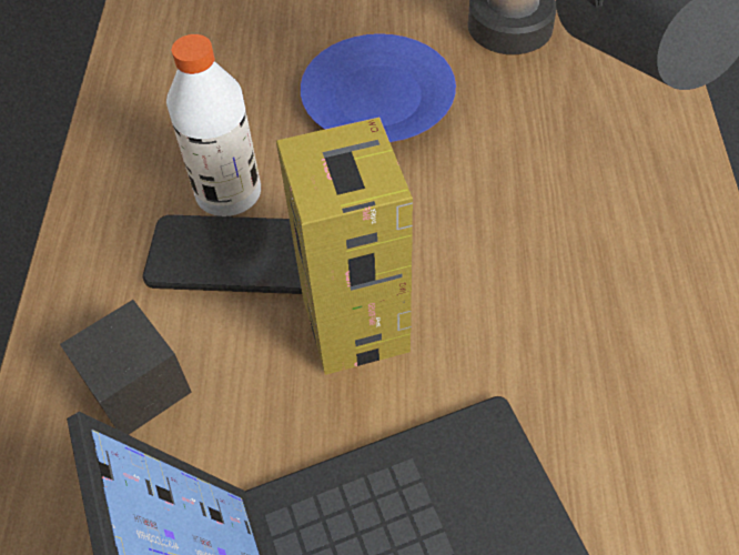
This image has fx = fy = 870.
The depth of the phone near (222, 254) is 0.74 m.
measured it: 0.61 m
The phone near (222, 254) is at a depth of 0.61 m.
